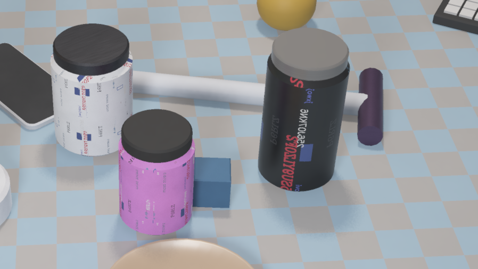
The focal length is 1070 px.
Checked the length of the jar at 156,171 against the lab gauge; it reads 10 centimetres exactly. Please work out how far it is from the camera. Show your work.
True size = 10.0 cm (as stated)
Opposite edges: (156, 109), (156, 235)
Size in the image = 235 - 109 = 126 px
Depth = focal length × true size / size in the image = 1070 × 10.0 / 126 = 84.9 cm
